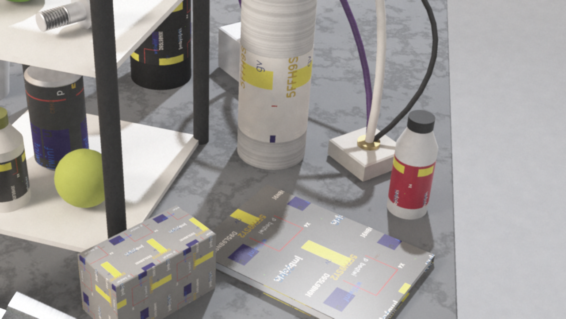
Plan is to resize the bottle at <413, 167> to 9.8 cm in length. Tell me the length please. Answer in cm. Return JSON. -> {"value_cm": 13.1}
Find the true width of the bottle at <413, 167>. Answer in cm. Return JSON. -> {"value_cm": 4.7}
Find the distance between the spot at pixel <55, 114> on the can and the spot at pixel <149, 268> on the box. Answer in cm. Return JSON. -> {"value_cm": 27.8}
